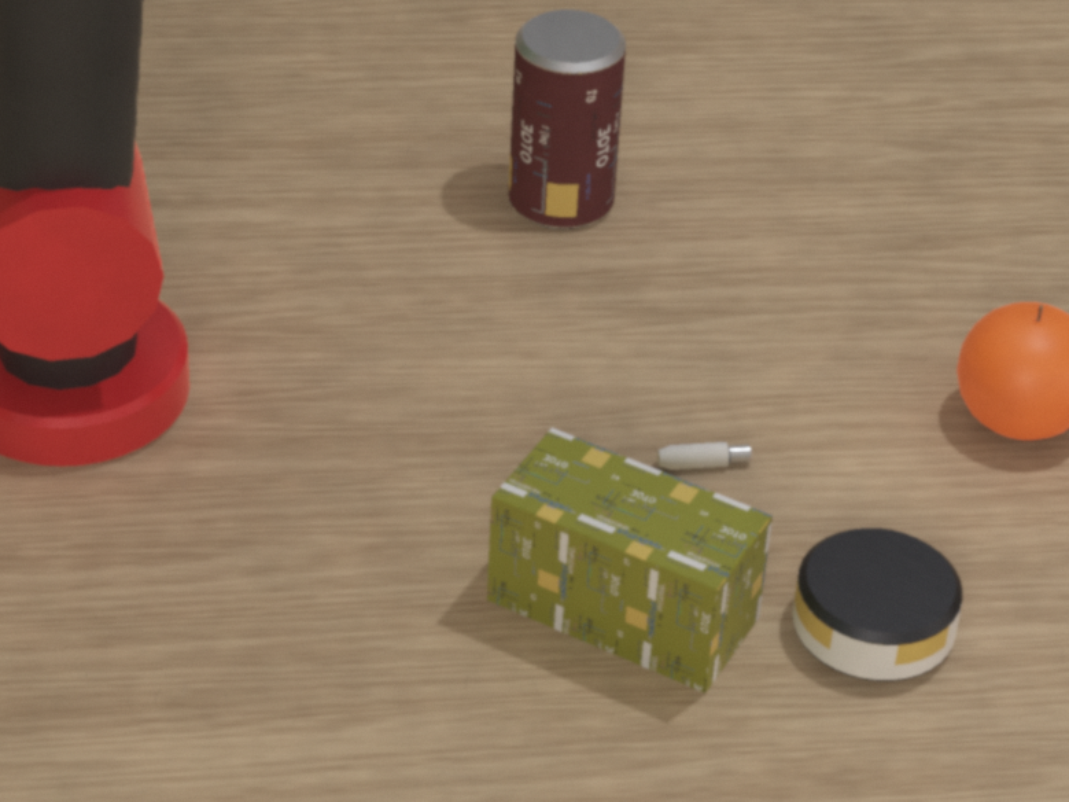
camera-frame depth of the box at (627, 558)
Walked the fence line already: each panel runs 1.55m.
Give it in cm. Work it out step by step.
Actual span ≈ 9.4 cm
Edge pixels: (590, 642), (659, 472)
Span in the image = sqrt((659 - 590)^2 + (642 - 472)^2) = 183 px
Focal length ≈ 2720 px
Depth = focal length * actual span / span in the image = 2720 * 9.4 / 183 = 139.7 cm
